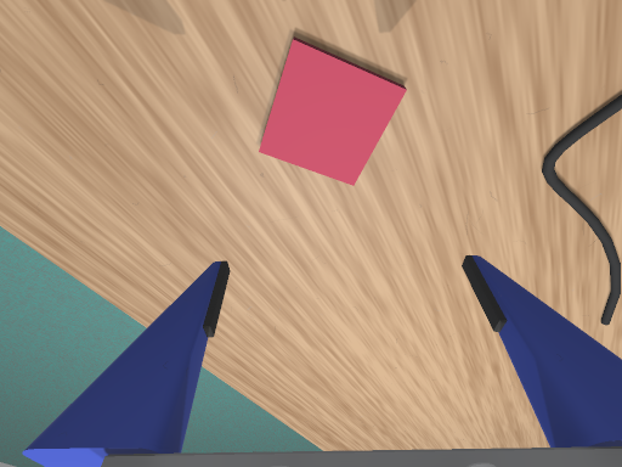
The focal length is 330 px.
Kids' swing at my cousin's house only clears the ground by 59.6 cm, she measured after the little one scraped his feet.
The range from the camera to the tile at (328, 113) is 18.4 cm.
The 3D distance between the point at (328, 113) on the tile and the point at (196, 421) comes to 279.3 cm.
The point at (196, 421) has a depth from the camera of 240.6 cm.
